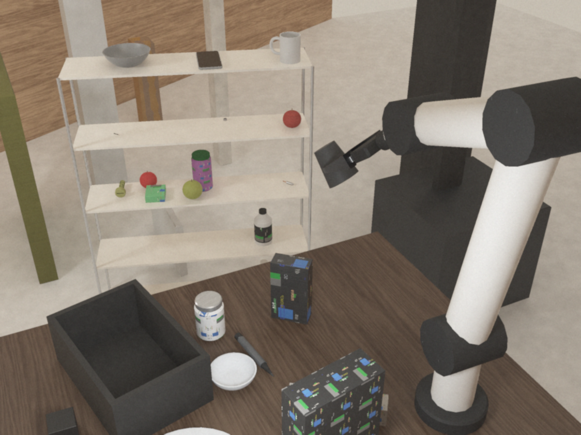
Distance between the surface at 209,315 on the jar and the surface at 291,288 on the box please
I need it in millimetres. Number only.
187

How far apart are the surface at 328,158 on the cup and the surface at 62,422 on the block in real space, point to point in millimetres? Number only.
779

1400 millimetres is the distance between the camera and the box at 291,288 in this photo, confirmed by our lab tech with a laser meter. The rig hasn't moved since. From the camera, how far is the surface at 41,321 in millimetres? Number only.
2502

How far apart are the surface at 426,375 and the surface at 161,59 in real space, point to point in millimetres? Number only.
1359

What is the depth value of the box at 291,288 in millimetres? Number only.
1400

